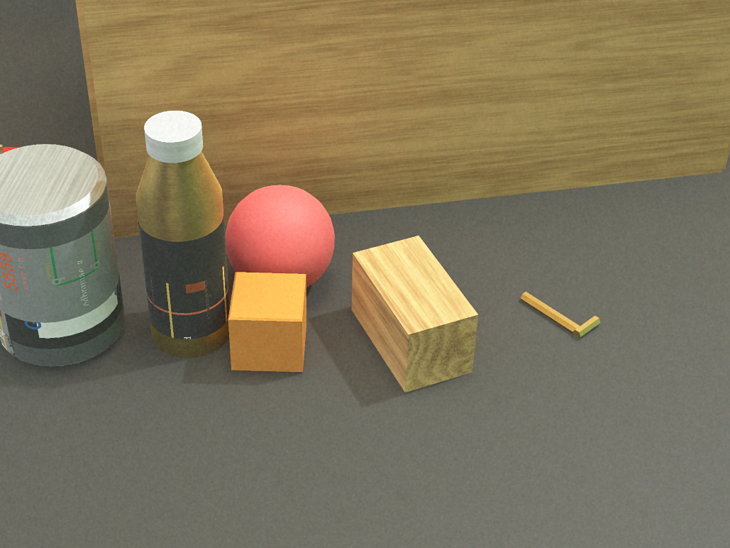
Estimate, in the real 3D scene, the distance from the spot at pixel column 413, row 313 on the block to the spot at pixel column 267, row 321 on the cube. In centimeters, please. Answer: 8.2 centimeters
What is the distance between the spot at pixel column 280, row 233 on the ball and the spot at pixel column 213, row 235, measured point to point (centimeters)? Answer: 5.8 centimeters
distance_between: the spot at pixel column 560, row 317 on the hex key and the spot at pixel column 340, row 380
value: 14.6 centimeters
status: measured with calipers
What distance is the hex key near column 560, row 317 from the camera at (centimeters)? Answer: 81.8 centimeters
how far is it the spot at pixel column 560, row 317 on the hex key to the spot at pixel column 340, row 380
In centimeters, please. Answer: 14.6 centimeters
